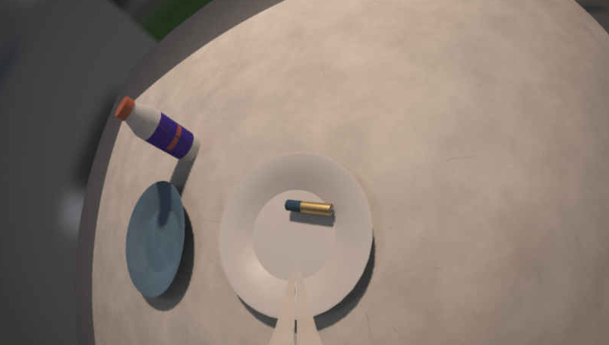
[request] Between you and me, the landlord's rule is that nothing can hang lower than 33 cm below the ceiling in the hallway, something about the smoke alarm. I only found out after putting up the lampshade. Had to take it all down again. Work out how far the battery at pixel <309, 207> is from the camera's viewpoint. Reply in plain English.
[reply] The battery at pixel <309, 207> is at a depth of 20.5 cm.
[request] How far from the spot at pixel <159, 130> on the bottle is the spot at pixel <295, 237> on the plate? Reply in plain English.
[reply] Measured point to point, the spot at pixel <295, 237> on the plate and the spot at pixel <159, 130> on the bottle are 22.1 cm apart.
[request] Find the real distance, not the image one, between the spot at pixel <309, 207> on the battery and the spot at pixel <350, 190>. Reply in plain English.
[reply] The distance from the spot at pixel <309, 207> on the battery to the spot at pixel <350, 190> is 3.9 cm.
